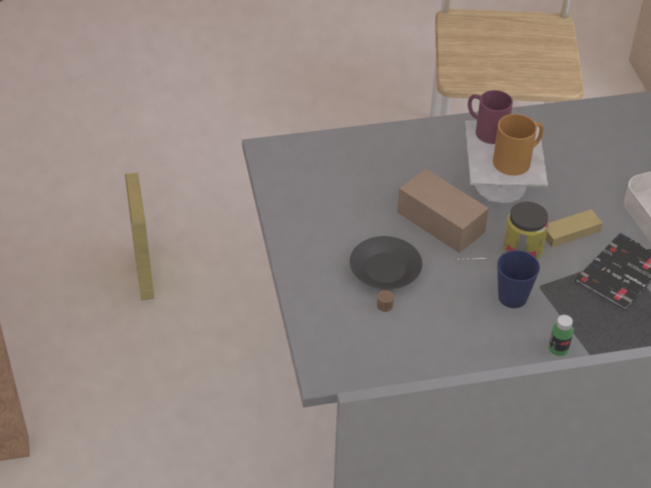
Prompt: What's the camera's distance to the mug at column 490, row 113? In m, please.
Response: 2.9 m

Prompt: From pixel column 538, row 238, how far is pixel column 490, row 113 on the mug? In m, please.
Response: 0.3 m

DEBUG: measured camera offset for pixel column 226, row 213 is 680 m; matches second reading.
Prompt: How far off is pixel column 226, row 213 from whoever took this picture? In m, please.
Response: About 4.1 m, going by the photo. Is 680 m a typo?

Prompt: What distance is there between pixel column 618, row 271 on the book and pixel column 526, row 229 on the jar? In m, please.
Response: 0.2 m

